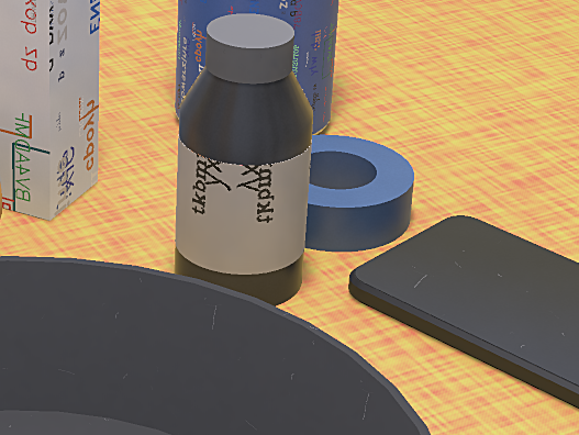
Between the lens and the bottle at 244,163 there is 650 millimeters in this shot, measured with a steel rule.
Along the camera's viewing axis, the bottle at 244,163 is 650 millimeters out.
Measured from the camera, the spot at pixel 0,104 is 712 millimeters away.
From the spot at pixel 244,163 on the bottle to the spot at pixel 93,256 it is 86 millimeters.
